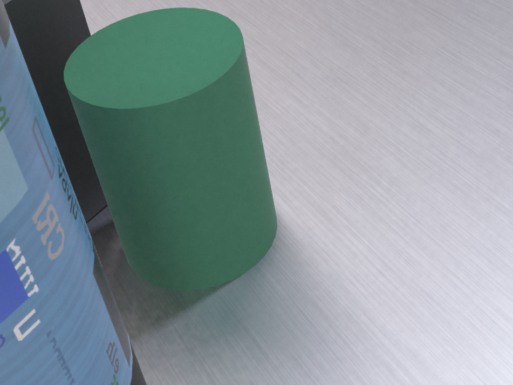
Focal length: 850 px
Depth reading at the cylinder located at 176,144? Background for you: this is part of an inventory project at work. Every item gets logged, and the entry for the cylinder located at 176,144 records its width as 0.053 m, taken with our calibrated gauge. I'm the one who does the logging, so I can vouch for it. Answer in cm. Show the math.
Physical size = 5.3 cm (from the question)
Endpoints: (98, 177), (258, 121)
Size in the image = √((258 − 98)² + (177 − 121)²) = 170 px
Distance = focal length × physical size / size in the image = 850 × 5.3 / 170 = 26.5 cm
